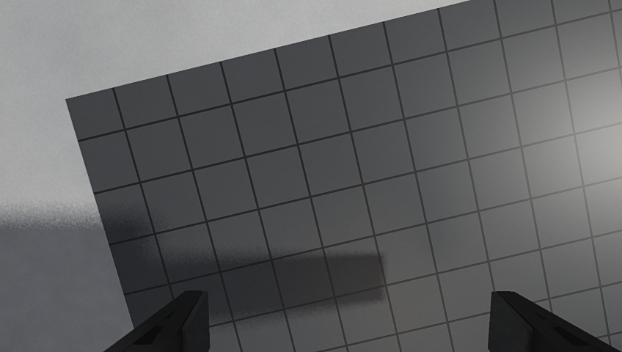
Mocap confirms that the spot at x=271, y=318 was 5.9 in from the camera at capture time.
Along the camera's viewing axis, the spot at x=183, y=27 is 5.5 in out.
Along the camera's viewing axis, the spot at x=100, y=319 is 5.9 in out.
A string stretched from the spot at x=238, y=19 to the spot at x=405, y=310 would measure 4.2 in.
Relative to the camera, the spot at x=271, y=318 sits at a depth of 5.9 in.
